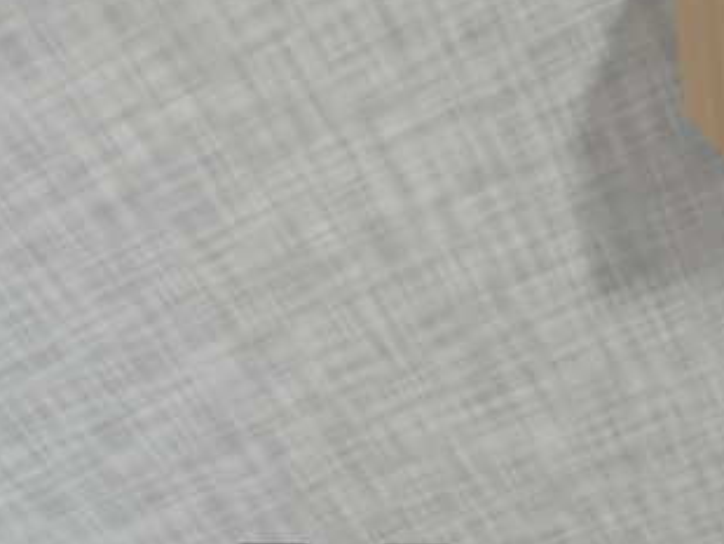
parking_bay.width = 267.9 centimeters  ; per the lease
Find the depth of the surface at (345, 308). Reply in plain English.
Estimated at 23.9 centimeters.
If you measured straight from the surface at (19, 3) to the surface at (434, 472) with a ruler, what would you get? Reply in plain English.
About 14.9 centimeters, straight-line.
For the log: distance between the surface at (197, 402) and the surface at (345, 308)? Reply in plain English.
I'd say 4.5 centimeters.
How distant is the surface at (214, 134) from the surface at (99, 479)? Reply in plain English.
I'd say 9.9 centimeters.
